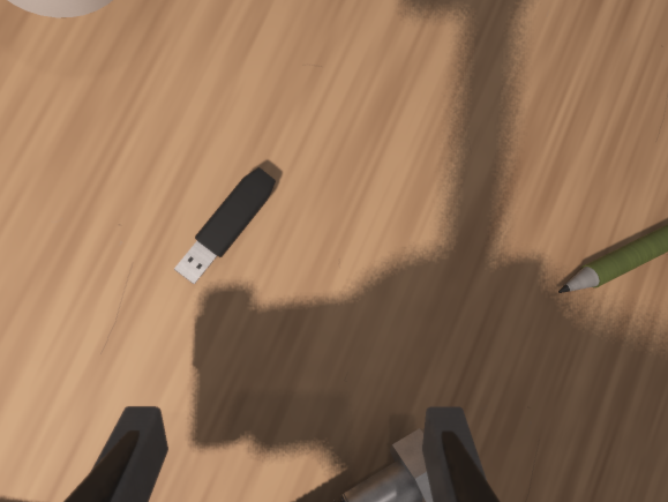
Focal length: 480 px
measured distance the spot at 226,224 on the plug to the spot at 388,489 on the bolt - 10.1 centimetres
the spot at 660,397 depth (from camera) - 20.4 centimetres
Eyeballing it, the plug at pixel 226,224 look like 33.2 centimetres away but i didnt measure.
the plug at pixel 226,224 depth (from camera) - 15.8 centimetres
